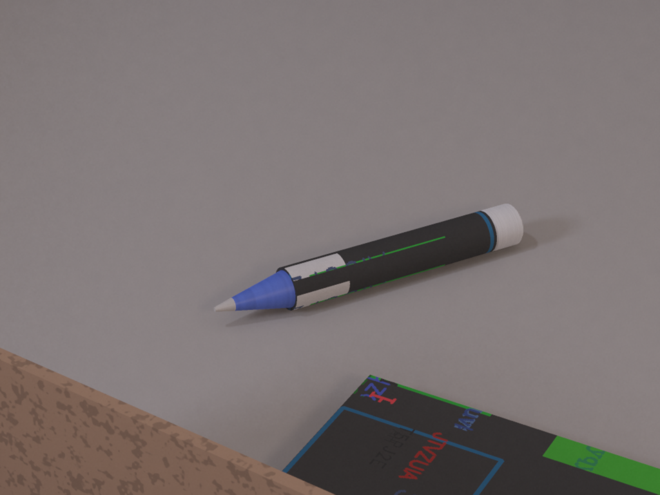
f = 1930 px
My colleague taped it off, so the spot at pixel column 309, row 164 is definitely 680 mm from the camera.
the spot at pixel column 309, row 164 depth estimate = 680 mm
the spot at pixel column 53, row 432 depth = 409 mm
